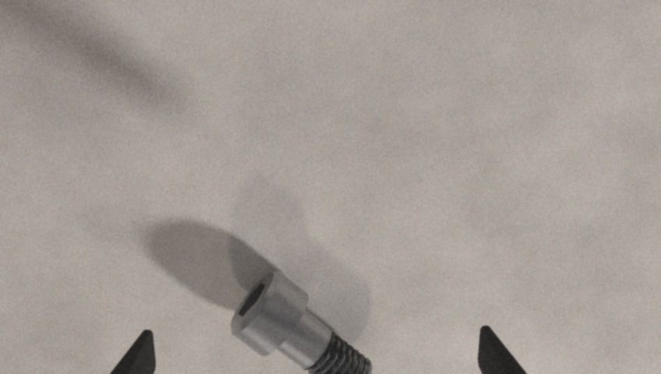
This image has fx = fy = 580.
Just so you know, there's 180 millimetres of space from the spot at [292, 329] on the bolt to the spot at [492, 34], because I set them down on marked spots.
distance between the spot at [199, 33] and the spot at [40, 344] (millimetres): 210
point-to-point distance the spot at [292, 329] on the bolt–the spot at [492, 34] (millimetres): 180
